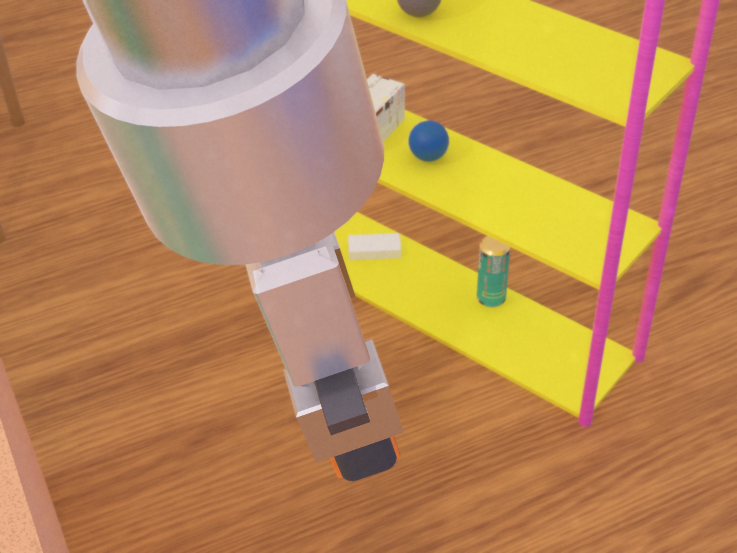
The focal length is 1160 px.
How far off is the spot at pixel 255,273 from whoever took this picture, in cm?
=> approx. 32.4cm
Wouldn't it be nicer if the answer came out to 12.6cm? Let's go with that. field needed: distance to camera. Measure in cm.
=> approx. 32.4cm
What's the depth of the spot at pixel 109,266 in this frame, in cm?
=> approx. 218.7cm
